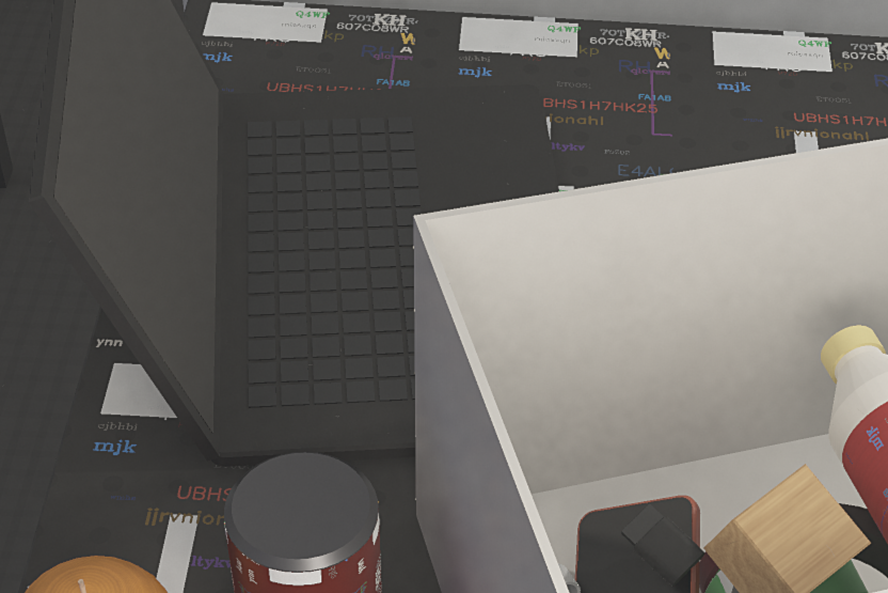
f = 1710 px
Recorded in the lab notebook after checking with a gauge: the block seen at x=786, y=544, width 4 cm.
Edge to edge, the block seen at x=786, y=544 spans 4 cm.
